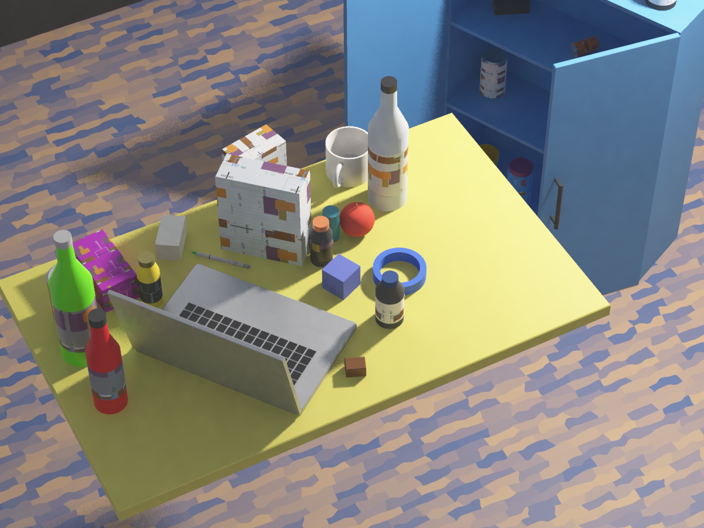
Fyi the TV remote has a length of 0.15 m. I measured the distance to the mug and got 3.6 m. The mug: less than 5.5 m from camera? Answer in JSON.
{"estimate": true}
